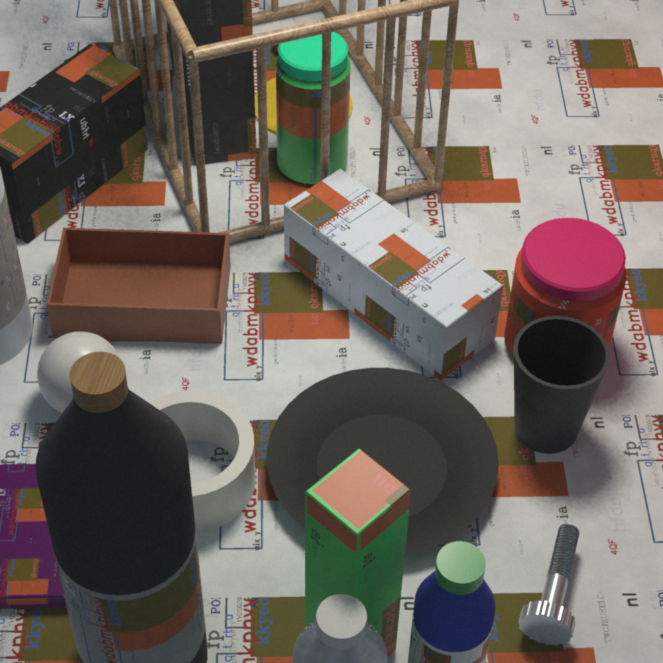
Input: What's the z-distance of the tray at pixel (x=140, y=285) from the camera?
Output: Roughly 125cm
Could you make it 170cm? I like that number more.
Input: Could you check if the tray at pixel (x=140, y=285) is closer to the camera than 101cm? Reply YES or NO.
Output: NO
